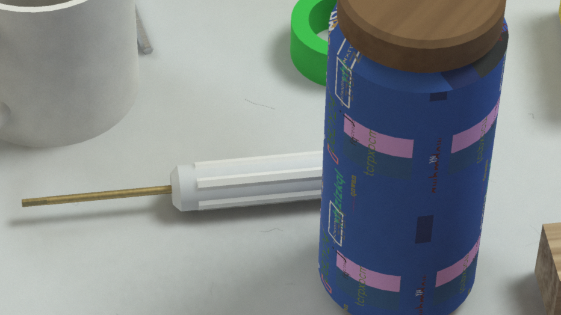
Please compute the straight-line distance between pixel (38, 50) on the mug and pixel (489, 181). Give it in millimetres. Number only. 192
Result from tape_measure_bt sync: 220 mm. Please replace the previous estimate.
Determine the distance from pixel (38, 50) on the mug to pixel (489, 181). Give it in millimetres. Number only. 220
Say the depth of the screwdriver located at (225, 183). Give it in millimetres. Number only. 856
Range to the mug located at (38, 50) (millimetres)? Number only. 851
